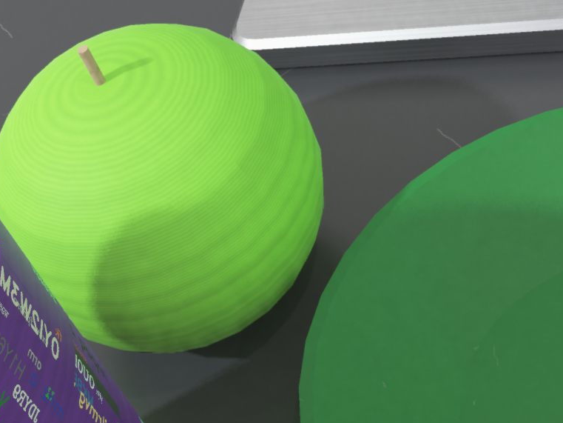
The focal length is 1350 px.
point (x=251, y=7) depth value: 40.2 cm.
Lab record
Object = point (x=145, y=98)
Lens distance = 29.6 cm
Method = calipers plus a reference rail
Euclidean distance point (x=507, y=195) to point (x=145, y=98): 9 cm.
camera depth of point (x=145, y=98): 29.6 cm.
